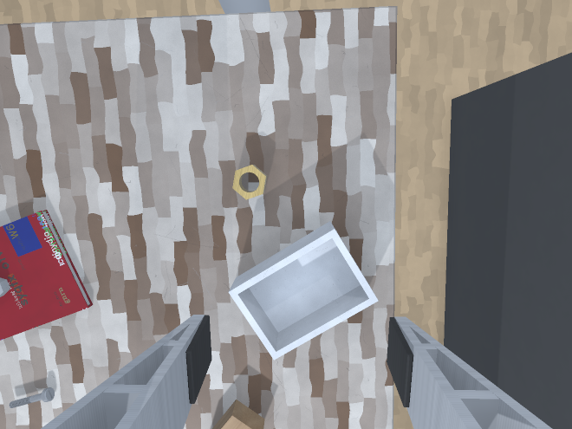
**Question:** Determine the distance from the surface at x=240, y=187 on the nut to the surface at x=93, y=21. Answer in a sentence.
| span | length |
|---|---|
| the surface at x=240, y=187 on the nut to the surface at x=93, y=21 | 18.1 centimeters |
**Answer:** I get 18.1 centimeters.

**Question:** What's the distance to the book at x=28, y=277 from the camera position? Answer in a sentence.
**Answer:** The camera is 33.1 centimeters from the book at x=28, y=277.

